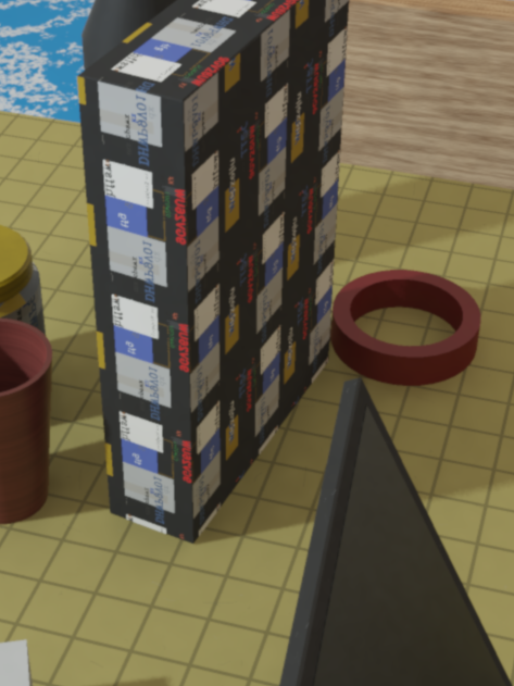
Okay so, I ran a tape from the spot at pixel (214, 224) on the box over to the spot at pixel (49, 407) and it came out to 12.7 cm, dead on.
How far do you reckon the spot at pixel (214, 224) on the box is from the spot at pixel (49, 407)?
12.7 cm
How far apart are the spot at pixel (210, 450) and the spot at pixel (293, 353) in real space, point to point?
around 8.9 cm
